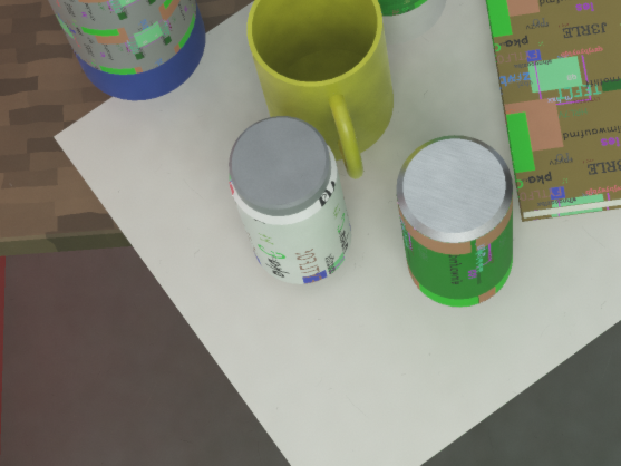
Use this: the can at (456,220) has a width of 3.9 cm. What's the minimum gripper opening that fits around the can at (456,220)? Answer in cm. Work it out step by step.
Real size ≈ 3.9 cm (your figure)
No estimate is needed, so the answer is 3.9 cm.
